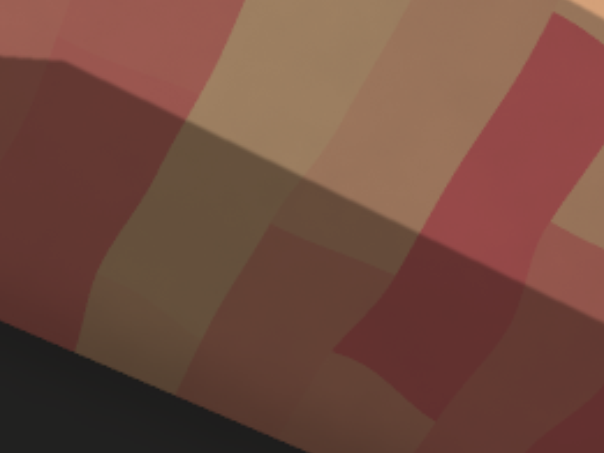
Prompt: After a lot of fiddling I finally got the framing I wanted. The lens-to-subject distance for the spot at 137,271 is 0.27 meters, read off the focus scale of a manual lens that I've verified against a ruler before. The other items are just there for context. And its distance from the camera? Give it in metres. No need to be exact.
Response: 0.27

